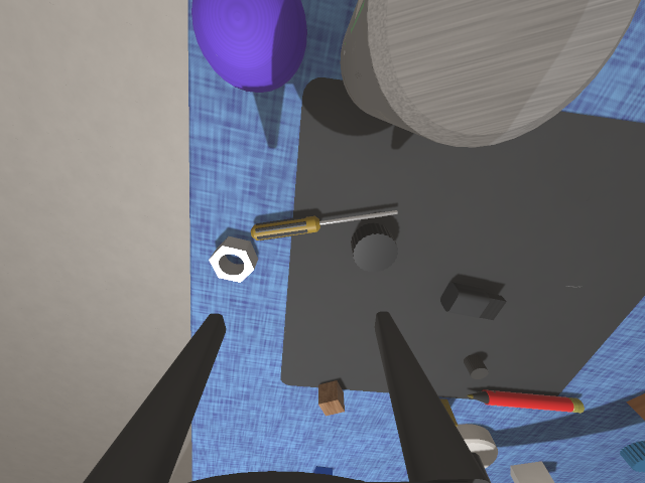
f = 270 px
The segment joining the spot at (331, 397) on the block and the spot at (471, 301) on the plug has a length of 18.3 centimeters.
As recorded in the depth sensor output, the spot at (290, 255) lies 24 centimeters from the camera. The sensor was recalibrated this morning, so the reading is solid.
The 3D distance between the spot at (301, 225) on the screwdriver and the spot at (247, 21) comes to 12.6 centimeters.
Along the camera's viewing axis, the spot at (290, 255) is 24 centimeters out.
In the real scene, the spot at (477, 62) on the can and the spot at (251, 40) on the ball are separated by 10 centimeters, point to point.
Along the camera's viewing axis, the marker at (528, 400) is 32 centimeters out.
